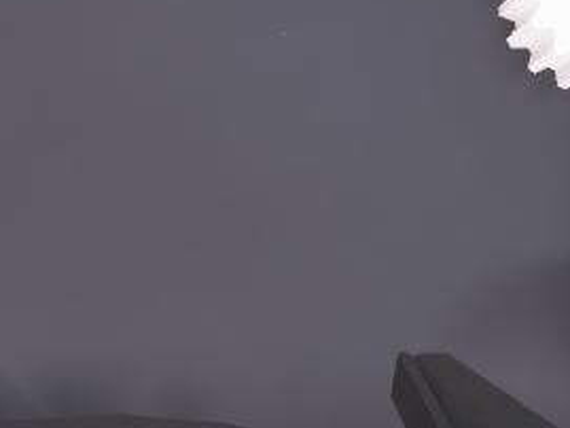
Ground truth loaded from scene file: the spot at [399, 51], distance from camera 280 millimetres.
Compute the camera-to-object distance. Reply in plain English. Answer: From what you told me, 280 millimetres.
